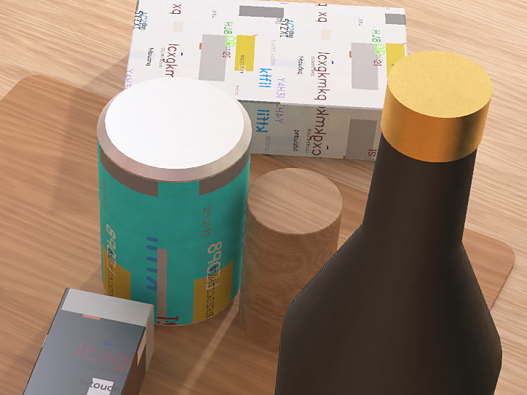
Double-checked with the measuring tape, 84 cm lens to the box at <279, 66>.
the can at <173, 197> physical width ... 7 cm
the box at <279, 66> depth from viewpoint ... 84 cm
